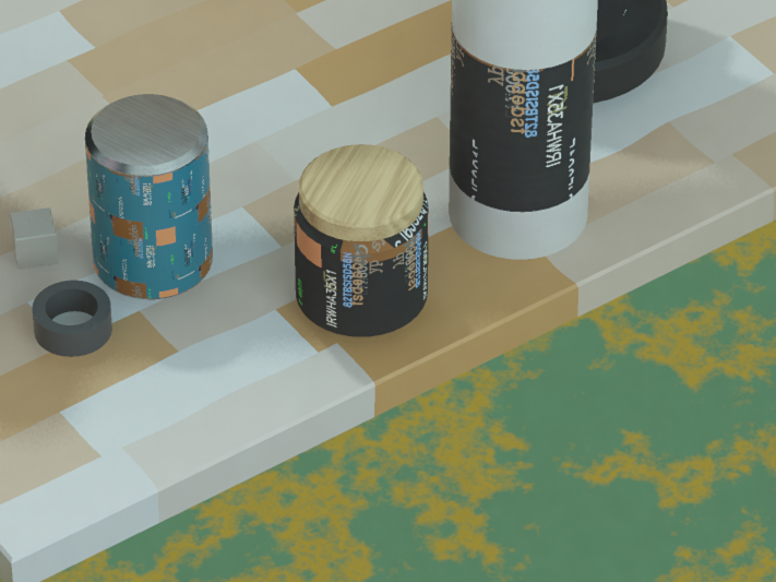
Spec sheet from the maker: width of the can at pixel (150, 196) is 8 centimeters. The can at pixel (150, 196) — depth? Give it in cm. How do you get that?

Physical span ~ 8.0 cm, as given
Edges: (88, 199), (209, 193)
Span in pixels = sqrt((209 - 88)**2 + (199 - 193)**2) = 121 px
Focal length ~ 3980 px
Depth = focal length * physical span / span in pixels = 3980 * 8.0 / 121 = 263.1 cm
